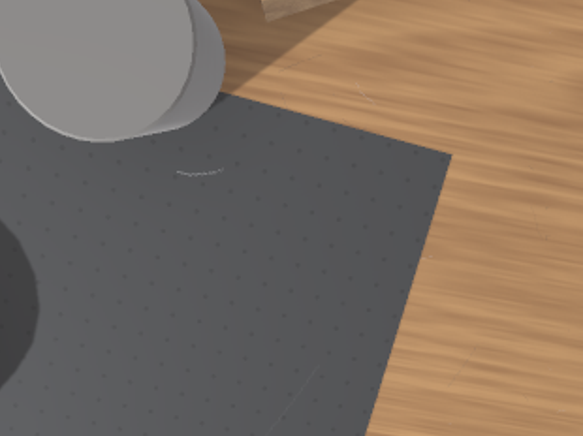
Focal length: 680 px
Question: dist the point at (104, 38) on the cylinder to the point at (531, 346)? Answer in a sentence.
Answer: The Euclidean distance from the point at (104, 38) on the cylinder to the point at (531, 346) measures 21.6 cm.

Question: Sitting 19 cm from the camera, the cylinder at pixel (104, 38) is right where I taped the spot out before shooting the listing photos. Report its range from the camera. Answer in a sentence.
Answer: Relative to the camera, the cylinder at pixel (104, 38) sits at a depth of 19 cm.

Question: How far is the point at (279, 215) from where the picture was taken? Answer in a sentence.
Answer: The z-distance from the camera to the point at (279, 215) is 28.5 cm.

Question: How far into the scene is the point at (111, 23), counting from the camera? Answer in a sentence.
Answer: Seen from the camera, the point at (111, 23) lies at a depth of 18.9 cm.

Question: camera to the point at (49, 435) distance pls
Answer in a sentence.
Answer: The camera sees the point at (49, 435) at a depth of 30.1 cm.

